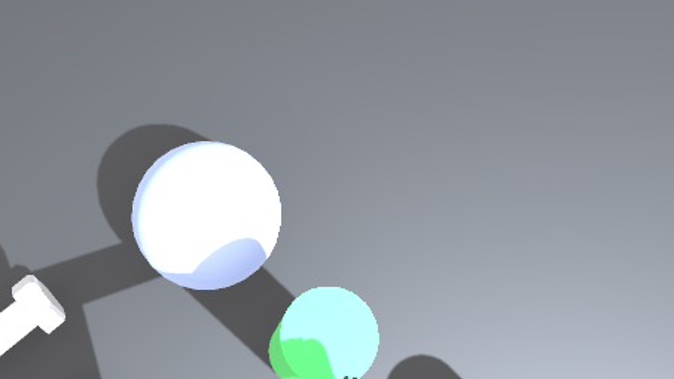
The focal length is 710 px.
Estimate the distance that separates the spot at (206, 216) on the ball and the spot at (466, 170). Going straight from the spot at (206, 216) on the ball to the spot at (466, 170) covers 3.8 inches.
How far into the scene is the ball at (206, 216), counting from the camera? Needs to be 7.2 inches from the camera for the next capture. The distance from the camera to the ball at (206, 216) is 7.3 inches.
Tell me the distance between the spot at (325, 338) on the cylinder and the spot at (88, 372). From the spot at (325, 338) on the cylinder to the spot at (88, 372) it is 3.8 inches.
